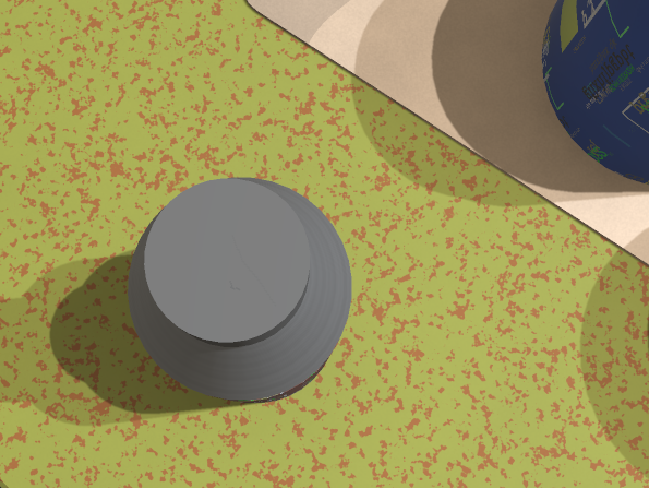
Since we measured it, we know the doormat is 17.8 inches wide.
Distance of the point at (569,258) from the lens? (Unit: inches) The camera is 11.6 inches from the point at (569,258).
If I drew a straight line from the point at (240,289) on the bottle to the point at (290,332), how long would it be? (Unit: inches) Estimated: 0.9 inches.
